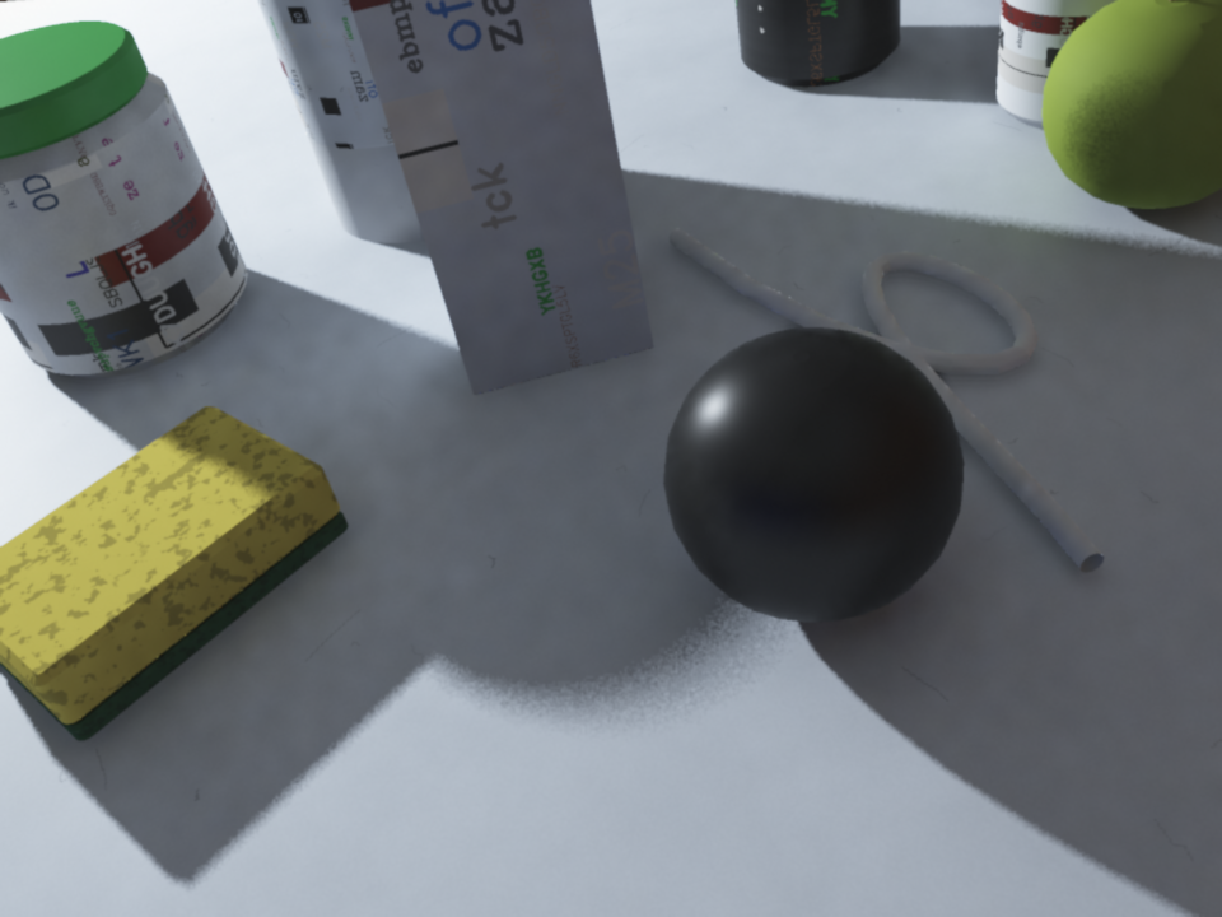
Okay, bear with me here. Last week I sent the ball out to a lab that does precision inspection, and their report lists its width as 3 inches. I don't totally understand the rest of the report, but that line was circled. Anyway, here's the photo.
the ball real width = 3 inches.
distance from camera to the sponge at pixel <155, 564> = 13.9 inches.
